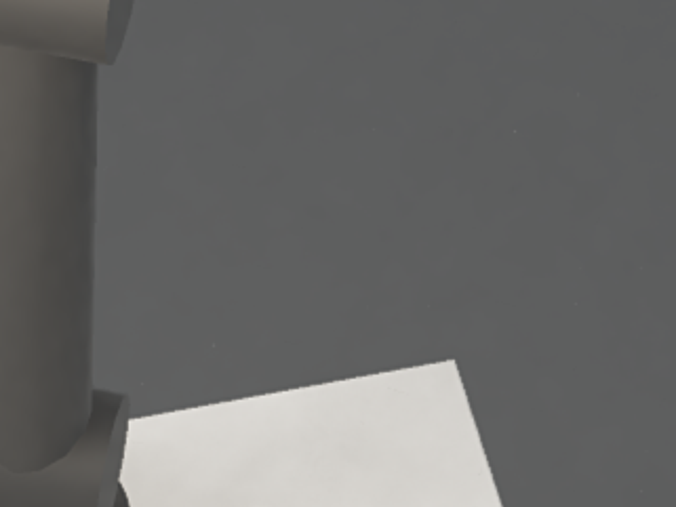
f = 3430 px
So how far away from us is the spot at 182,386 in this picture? About 12 feet.
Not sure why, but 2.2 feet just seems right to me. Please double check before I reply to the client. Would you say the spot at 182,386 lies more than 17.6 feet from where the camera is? no
